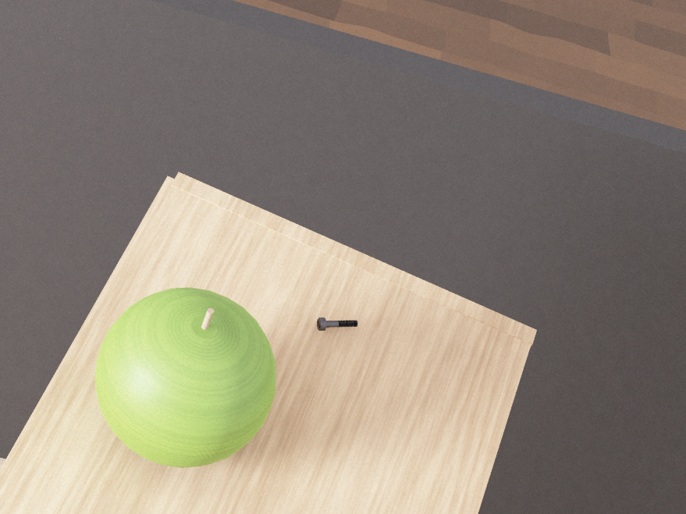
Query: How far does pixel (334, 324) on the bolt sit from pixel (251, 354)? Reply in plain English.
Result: They're about 3.9 inches apart.
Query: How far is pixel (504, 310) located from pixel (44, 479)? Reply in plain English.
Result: 22 inches or so.
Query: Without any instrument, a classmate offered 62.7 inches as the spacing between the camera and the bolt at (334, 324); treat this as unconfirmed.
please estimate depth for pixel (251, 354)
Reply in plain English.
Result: Pixel (251, 354) sits about 26.3 inches away.
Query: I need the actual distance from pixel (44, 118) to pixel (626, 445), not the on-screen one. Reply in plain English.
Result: About 19.1 inches apart.
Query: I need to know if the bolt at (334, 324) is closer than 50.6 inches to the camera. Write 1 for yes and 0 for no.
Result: 1
